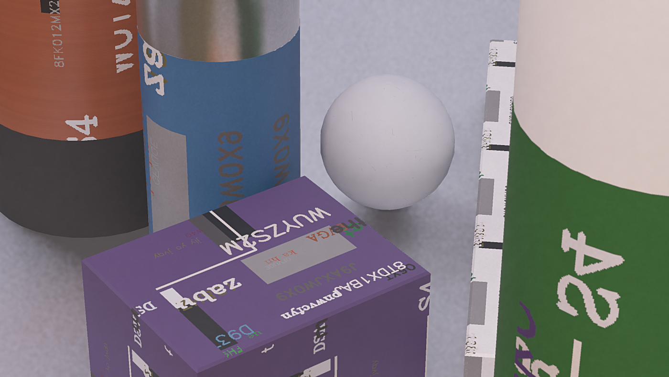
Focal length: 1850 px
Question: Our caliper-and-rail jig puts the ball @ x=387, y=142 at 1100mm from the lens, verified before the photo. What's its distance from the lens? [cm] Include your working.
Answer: Distance from the camera = 110.0 cm (given)
No estimate is needed, so the answer is 110.0 cm.
